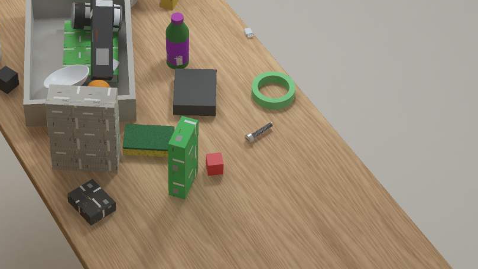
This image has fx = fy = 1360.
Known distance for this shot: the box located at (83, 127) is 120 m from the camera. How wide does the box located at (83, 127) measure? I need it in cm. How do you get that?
120 m can't be right, so I'll go by the picture.
Distance from the camera ≈ 299.4 cm
Edge pixels: (47, 126), (118, 130)
Apparent size = sqrt((118 - 47)^2 + (130 - 126)^2) = 71 px
True size = distance from the camera * apparent size / focal length = 299.4 * 71 / 1360 = 15.6 cm
